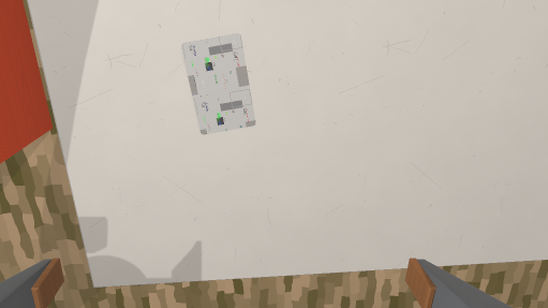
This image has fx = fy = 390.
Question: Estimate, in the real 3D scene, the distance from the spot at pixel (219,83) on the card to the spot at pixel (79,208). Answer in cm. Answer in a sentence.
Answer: A straight line from the spot at pixel (219,83) on the card to the spot at pixel (79,208) would be 19.4 cm long.

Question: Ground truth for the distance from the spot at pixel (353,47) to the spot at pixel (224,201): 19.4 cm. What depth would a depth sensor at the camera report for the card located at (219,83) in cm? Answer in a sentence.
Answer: The distance between the lens and the card located at (219,83) is 35.6 cm.

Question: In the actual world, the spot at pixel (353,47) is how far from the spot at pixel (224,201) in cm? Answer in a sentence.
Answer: In the real scene, the spot at pixel (353,47) and the spot at pixel (224,201) are separated by 19.4 cm, point to point.

